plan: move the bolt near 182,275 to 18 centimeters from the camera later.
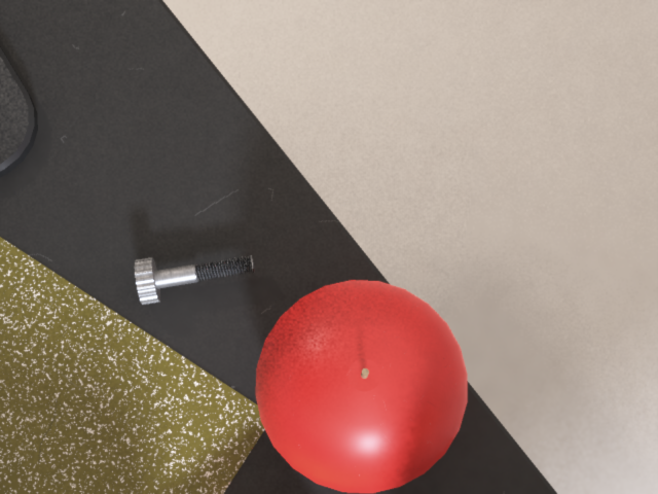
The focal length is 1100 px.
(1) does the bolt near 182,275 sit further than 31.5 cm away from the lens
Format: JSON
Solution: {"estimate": true}
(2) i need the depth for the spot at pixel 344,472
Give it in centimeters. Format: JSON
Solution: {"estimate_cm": 39.9}
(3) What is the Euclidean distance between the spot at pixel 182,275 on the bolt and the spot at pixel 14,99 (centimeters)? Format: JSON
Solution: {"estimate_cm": 11}
